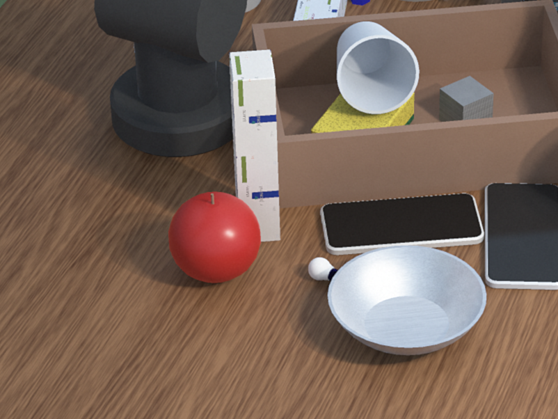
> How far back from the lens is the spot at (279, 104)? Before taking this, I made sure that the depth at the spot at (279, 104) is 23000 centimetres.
That 23000 centimetres doesn't fit this picture. I'd estimate 218 centimetres.
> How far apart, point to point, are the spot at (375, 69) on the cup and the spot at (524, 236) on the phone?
Roughly 26 centimetres.
